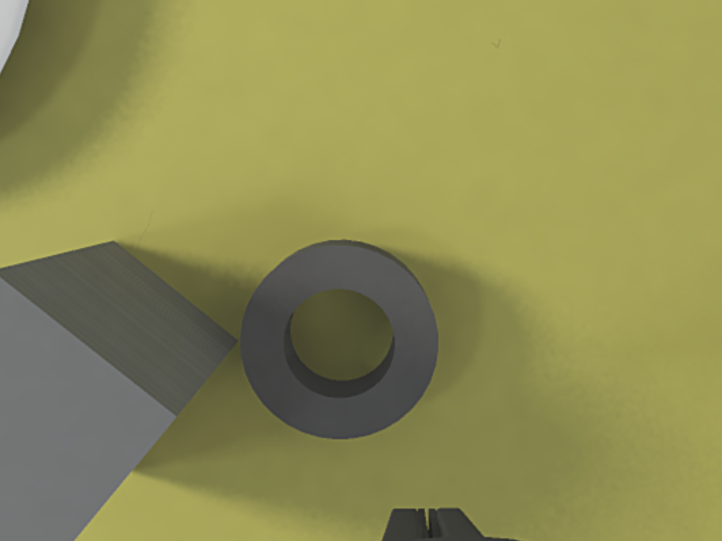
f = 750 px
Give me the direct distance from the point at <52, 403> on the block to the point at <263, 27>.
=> That's roughly 12.4 cm.
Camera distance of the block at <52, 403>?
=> It's about 15.9 cm away.
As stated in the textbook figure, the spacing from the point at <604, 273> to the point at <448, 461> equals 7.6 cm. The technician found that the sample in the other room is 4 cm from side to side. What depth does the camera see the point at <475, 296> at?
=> It's 22.9 cm away.
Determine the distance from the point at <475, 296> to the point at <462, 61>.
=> 7 cm
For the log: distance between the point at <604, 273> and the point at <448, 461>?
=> I get 7.6 cm.
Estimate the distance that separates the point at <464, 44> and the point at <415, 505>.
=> Straight line: 14.3 cm.
